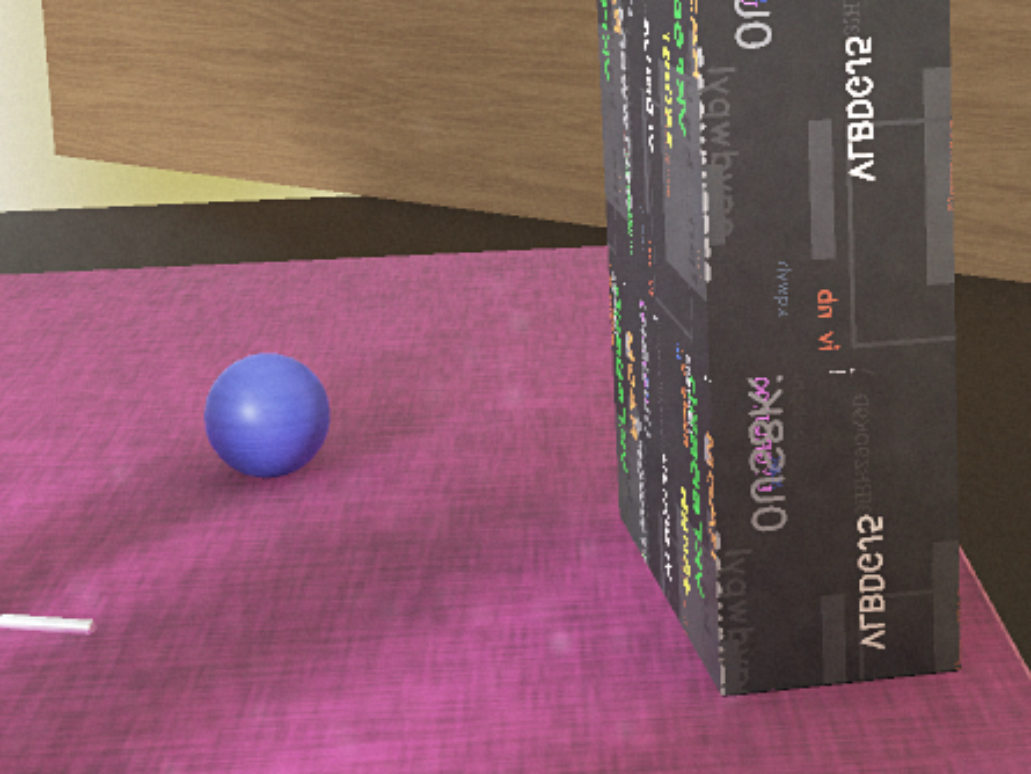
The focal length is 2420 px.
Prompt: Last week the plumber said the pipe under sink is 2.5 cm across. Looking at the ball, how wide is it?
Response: 4 cm

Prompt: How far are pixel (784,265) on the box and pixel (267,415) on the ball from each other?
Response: 26 cm

